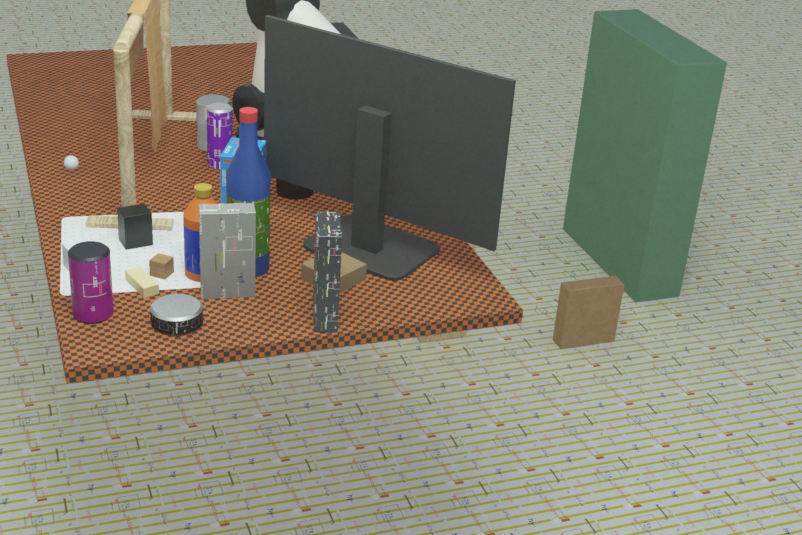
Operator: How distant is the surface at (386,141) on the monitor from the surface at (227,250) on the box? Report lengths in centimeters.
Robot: They're about 34 cm apart.
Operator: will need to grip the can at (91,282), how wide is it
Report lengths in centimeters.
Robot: Probably around 6 cm.
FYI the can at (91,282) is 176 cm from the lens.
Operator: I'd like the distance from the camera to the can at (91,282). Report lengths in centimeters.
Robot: You said it's 176 cm.
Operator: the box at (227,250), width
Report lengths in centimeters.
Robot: 8 cm wide.
